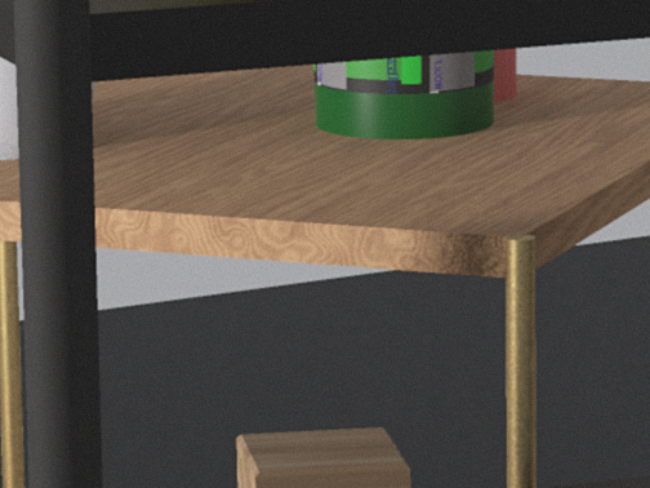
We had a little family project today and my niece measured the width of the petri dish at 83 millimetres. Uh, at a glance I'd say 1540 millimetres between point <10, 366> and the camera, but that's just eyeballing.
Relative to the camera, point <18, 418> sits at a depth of 1537 millimetres.
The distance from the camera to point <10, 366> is 1532 millimetres.
